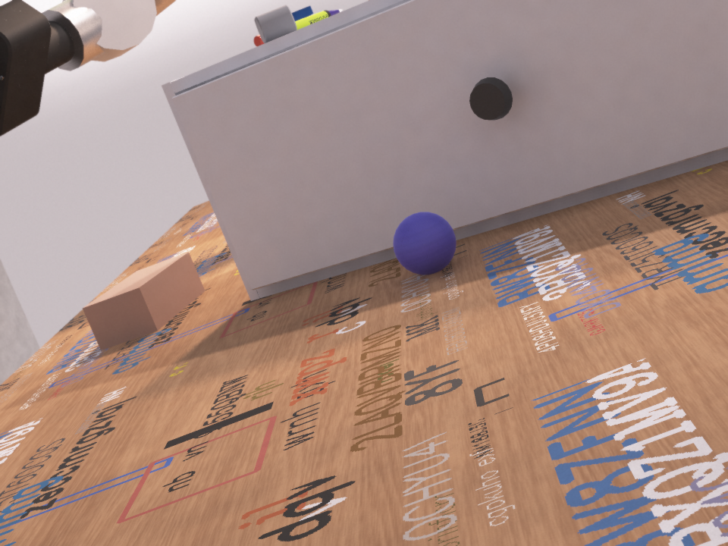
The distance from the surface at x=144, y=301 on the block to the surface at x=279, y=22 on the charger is 0.25 m.
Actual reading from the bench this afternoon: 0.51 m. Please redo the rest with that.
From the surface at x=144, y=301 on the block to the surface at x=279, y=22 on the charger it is 0.51 m.
